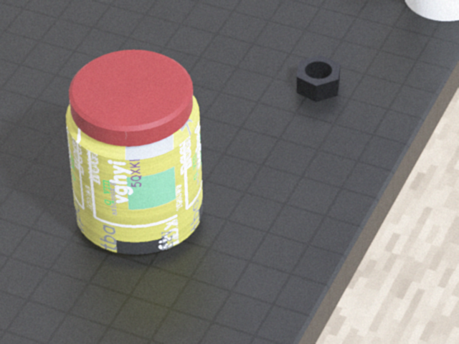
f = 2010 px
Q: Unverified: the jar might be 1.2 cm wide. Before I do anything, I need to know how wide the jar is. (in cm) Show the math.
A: Depth ≈ 111.1 cm
Opposite edges: (69, 155), (200, 149)
Apparent size = sqrt((200 - 69)^2 + (155 - 149)^2) = 131 px
Real size = depth * apparent size / focal length = 111.1 * 131 / 2010 = 7.2 cm
